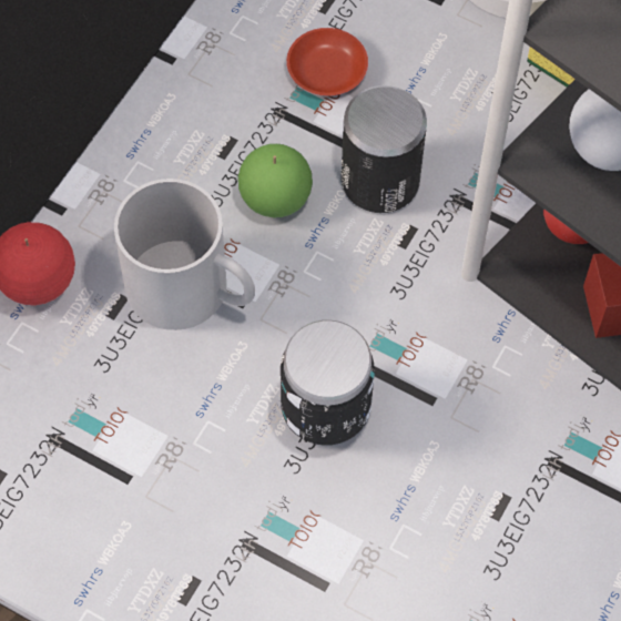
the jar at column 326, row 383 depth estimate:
1.5 m
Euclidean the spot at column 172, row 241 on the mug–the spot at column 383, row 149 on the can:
0.2 m
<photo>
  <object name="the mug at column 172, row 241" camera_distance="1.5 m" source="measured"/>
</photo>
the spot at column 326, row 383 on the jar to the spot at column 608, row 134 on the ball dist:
0.3 m
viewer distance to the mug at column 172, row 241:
1.5 m
